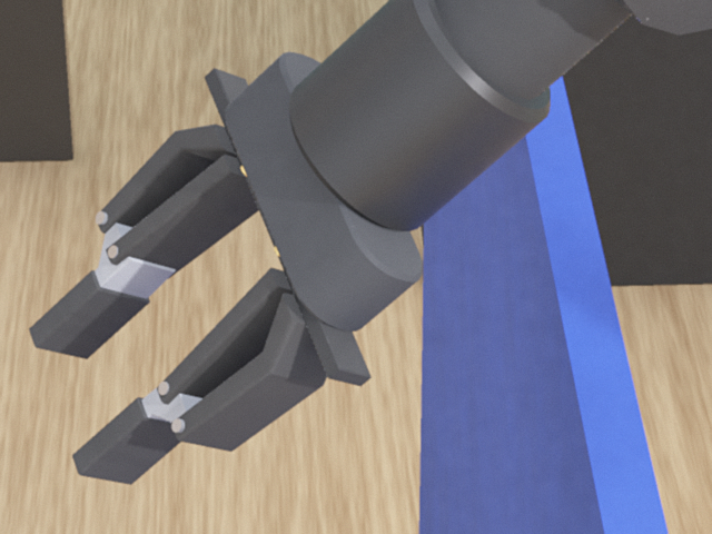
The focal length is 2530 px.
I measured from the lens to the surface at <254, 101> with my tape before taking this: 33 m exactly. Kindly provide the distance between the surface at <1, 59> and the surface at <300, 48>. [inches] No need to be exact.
19 inches.
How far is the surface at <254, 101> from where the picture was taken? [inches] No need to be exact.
I think there's been a mix-up: it looks like 33 inches, not 33 m.
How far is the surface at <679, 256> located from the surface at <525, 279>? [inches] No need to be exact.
69 inches.
